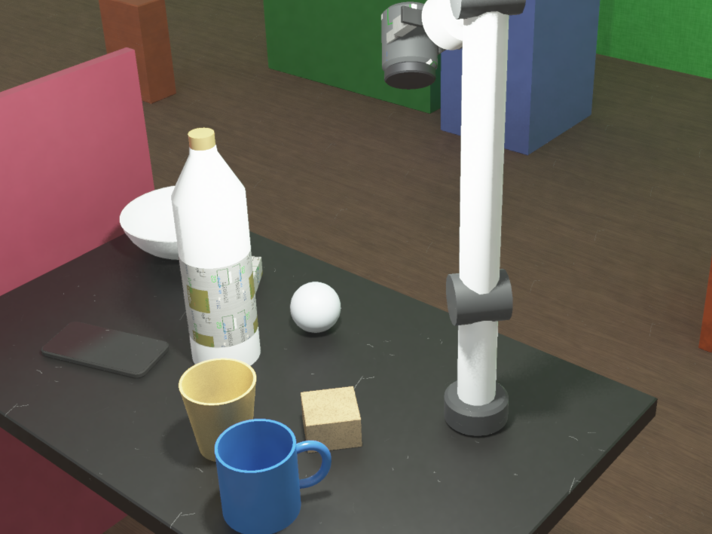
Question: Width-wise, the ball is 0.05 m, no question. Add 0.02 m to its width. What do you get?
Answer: 0.07 m

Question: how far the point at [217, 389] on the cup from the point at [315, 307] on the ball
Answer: 0.155 m

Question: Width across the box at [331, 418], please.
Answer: 0.05 m

